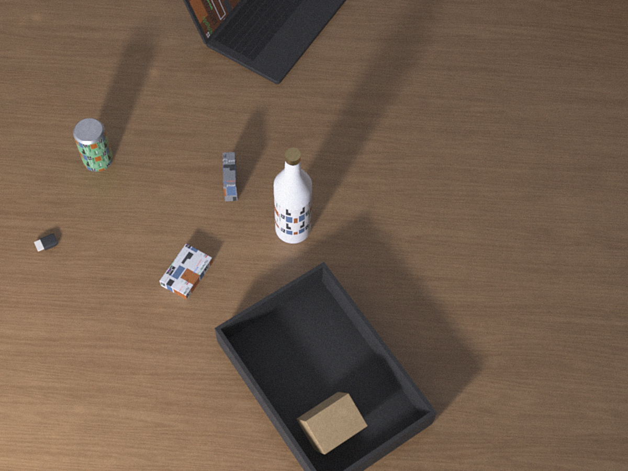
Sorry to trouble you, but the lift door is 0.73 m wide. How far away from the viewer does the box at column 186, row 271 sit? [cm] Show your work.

Real span ≈ 10.5 cm
Edges: (172, 291), (200, 251)
Span in the image = sqrt((200 - 172)^2 + (291 - 251)^2) = 49 px
Focal length ≈ 1030 px
Distance = focal length * real span / span in the image = 1030 * 10.5 / 49 = 220.7 cm
